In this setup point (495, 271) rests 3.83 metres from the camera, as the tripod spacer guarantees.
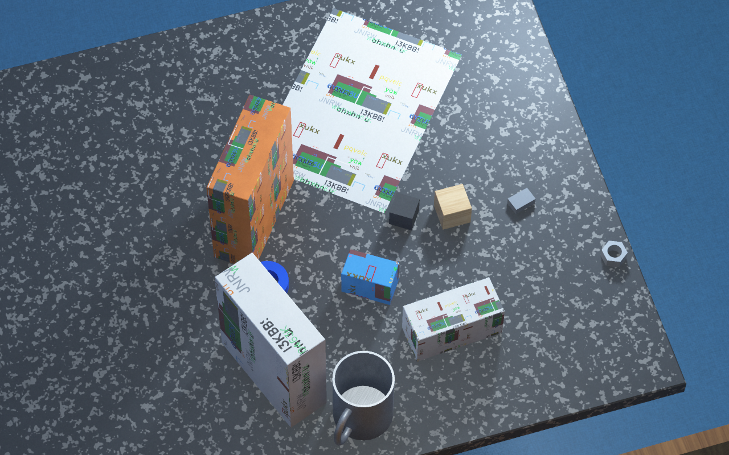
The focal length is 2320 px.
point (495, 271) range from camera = 3.83 metres.
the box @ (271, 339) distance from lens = 3.51 metres.
